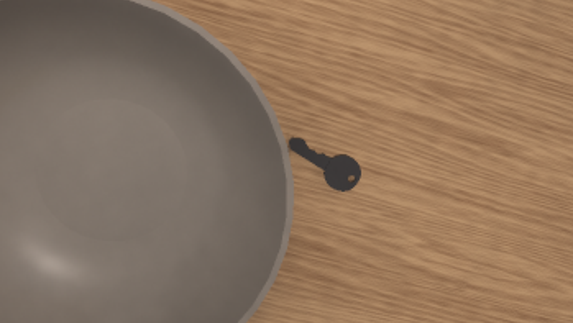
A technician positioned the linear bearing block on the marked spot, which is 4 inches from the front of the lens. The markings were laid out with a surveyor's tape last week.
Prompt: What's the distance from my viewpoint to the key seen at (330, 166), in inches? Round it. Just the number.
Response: 12

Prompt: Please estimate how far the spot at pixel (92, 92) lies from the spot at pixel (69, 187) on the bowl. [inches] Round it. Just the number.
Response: 2

